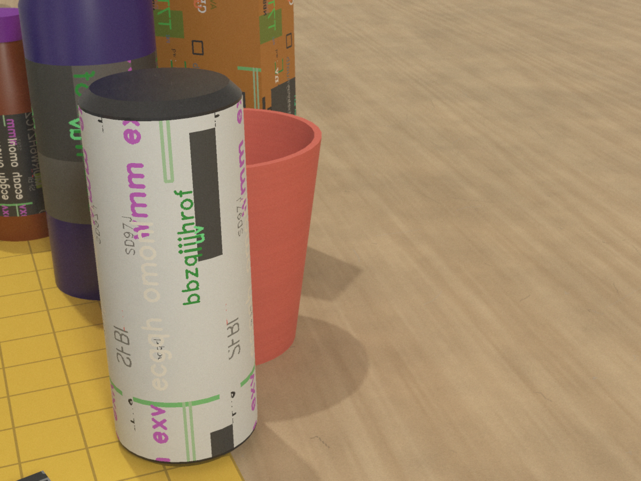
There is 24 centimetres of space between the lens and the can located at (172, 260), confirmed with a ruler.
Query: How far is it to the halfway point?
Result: 12 centimetres.
